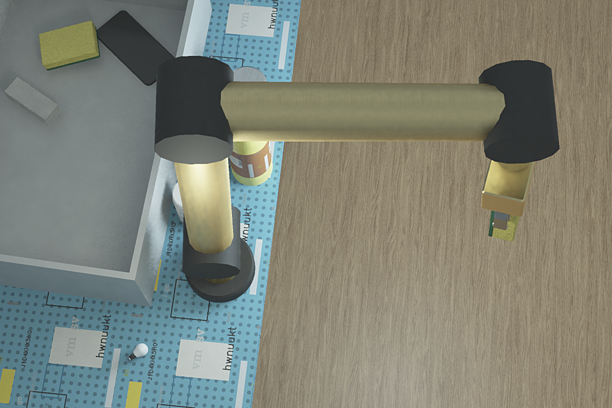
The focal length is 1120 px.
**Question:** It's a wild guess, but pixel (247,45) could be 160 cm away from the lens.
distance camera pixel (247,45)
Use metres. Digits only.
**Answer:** 2.16

